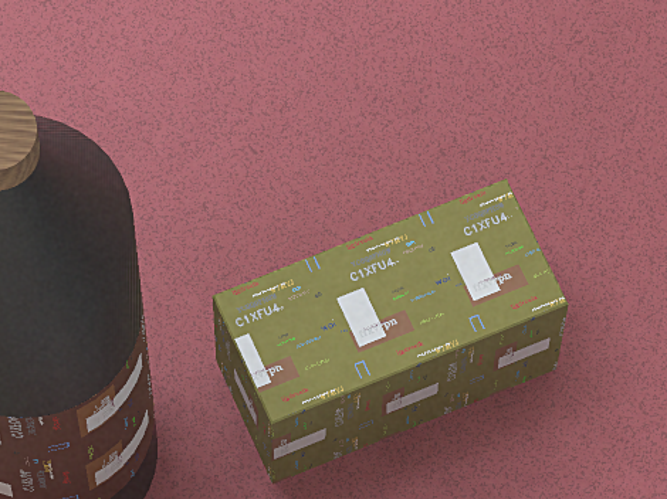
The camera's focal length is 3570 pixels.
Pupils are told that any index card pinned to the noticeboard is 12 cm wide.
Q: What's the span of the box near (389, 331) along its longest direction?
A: It's about 14 cm long.
